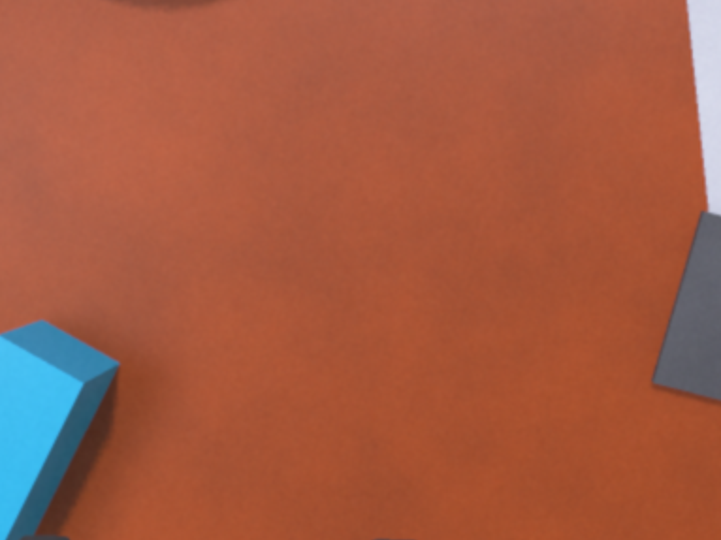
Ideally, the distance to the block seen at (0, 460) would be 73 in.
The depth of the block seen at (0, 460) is 11 in.
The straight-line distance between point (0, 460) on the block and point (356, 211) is 5 in.
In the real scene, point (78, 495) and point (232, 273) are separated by 3 in, point to point.
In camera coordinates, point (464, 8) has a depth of 11 in.
